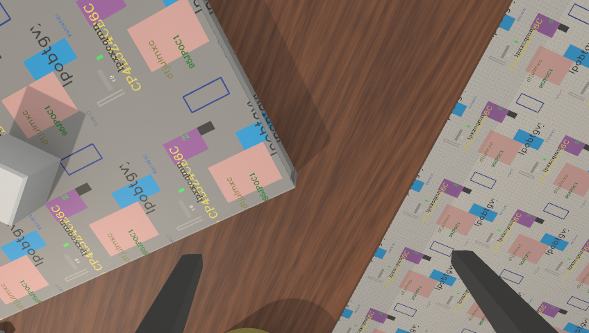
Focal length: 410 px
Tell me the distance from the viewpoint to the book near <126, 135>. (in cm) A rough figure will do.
around 19 cm

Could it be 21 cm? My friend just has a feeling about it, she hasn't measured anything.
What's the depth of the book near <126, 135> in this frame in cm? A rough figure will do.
around 19 cm

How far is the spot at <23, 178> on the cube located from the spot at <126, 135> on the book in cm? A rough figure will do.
around 4 cm

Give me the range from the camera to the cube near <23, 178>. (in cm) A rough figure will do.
around 17 cm

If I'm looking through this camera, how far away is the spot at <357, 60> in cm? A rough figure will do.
around 20 cm

